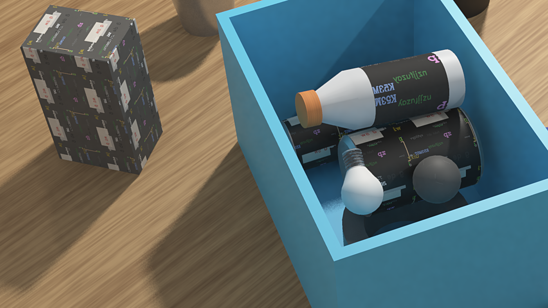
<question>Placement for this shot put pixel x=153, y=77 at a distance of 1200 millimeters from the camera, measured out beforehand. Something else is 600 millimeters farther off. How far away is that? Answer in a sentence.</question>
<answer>That would be 1800 millimeters.</answer>
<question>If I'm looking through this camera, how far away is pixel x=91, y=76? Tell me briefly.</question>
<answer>1013 millimeters.</answer>
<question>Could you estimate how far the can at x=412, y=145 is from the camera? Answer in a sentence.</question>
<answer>The camera is 932 millimeters from the can at x=412, y=145.</answer>
